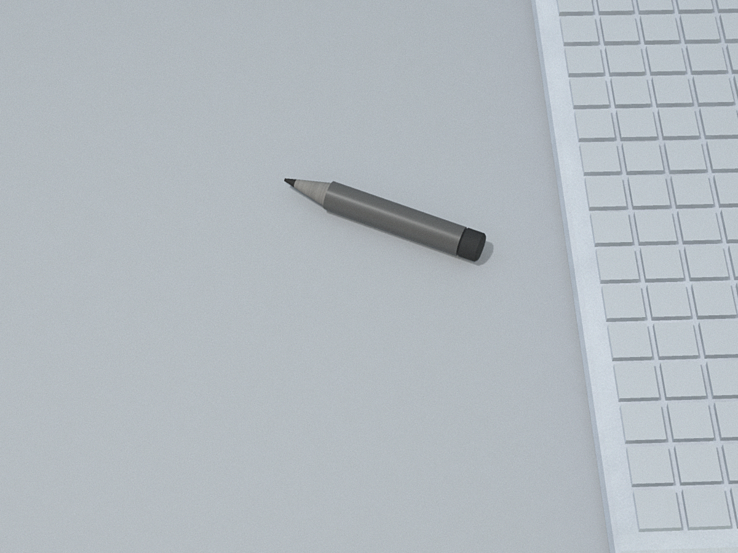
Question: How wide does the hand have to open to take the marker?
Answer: 13 mm

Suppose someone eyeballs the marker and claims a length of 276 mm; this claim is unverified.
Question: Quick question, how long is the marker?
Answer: 94 mm

